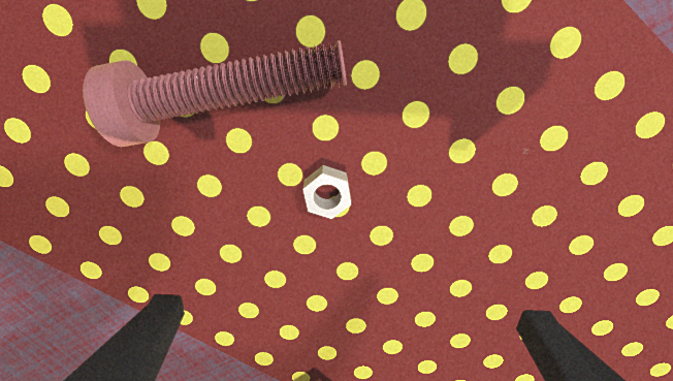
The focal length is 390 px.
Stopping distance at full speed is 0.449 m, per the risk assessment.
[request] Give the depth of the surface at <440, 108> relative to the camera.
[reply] 0.164 m.
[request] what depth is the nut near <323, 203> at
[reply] 0.176 m.
